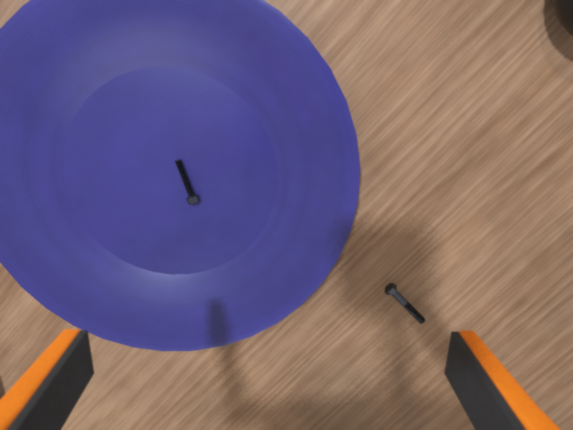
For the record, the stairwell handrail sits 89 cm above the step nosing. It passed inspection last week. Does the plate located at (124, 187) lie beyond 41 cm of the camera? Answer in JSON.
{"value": false}

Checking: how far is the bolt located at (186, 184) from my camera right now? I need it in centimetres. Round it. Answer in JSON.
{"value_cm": 26}

